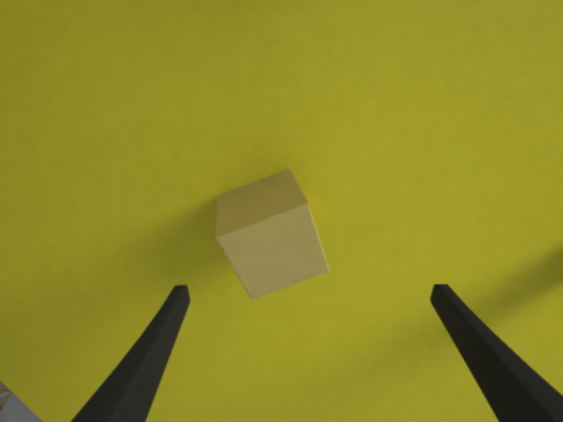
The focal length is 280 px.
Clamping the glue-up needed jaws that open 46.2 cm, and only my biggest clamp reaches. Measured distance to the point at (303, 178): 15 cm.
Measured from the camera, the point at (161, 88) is 11.7 cm away.
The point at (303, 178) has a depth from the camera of 15 cm.
